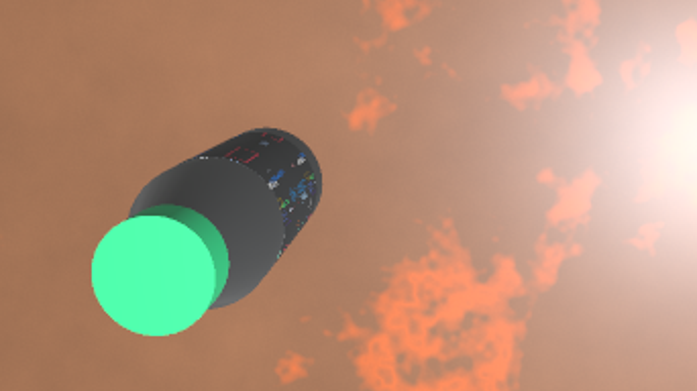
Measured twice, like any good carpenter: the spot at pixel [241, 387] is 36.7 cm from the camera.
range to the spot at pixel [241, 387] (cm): 36.7
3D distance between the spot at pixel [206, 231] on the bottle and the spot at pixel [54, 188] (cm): 15.6
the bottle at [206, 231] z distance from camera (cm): 22.6
